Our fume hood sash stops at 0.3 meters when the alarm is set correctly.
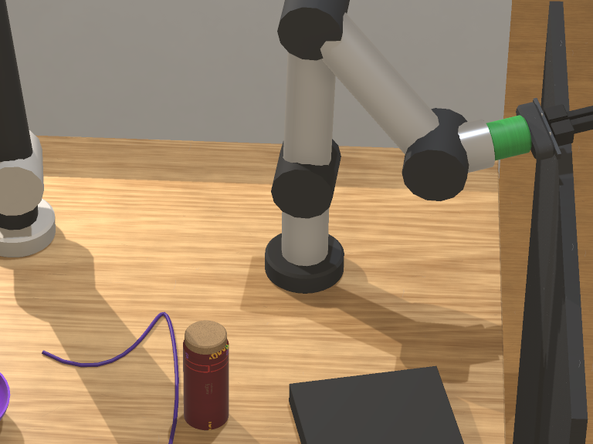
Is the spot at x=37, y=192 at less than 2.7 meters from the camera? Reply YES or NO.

NO.

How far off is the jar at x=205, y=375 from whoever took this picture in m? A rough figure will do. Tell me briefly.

3.9 meters from the camera.

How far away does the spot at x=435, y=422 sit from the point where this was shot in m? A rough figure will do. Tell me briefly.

4 meters or so.

